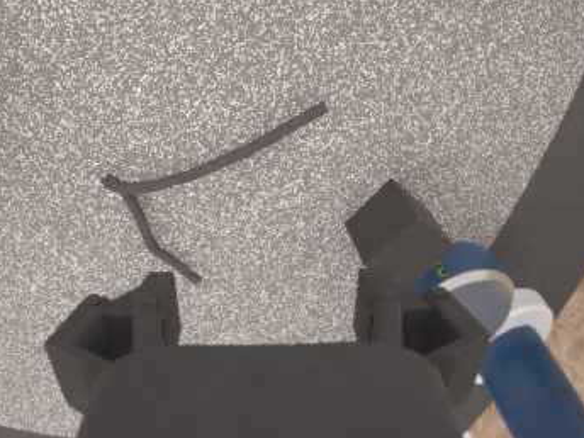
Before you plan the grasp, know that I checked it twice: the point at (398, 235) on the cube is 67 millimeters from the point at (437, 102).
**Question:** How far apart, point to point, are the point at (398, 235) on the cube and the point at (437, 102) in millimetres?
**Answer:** 67 millimeters

